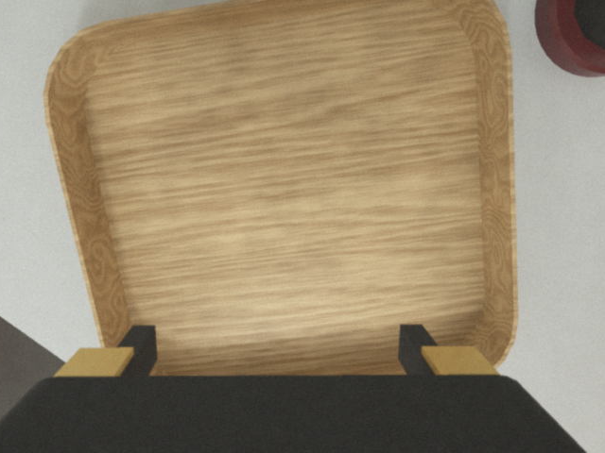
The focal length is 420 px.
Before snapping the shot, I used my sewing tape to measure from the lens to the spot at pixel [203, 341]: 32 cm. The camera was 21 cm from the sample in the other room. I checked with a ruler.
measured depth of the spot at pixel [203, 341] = 32 cm.
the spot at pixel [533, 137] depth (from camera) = 29 cm.
